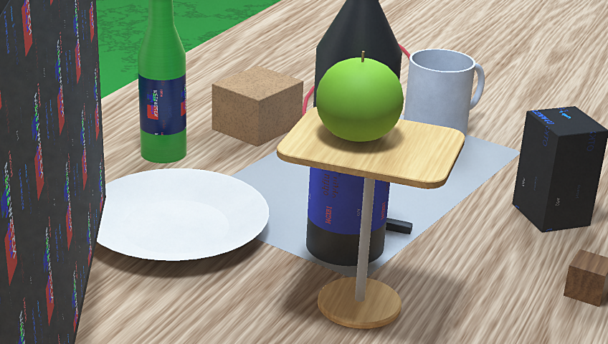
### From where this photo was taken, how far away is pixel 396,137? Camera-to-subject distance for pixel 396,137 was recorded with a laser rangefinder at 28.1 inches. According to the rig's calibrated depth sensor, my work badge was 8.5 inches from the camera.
28.1 inches

